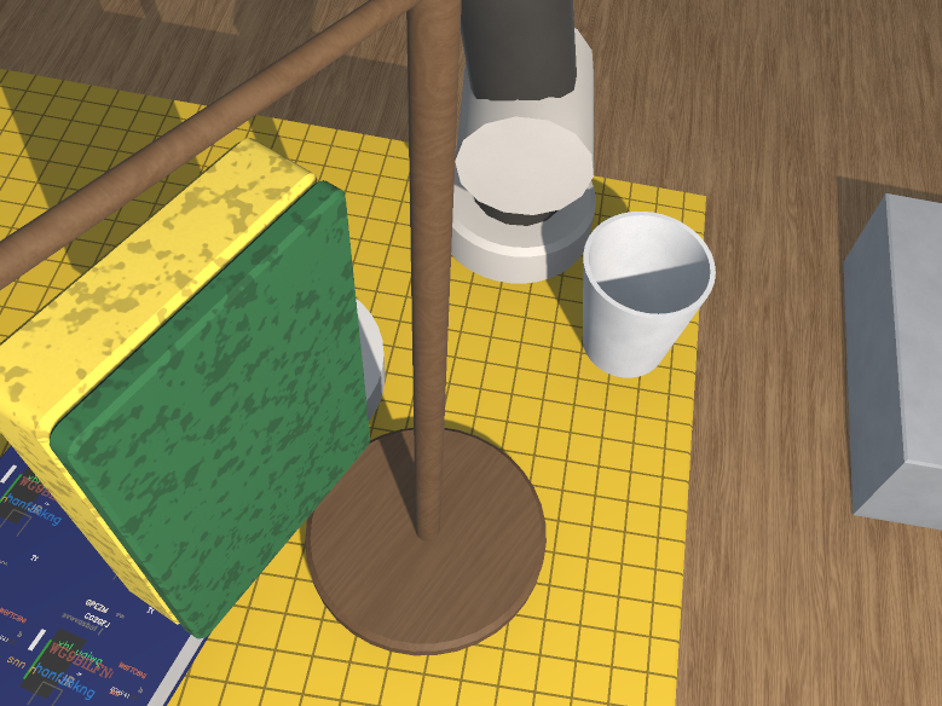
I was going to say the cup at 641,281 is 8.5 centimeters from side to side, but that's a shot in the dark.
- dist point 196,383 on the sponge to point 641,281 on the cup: 43 centimeters.
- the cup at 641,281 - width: 7 centimeters.
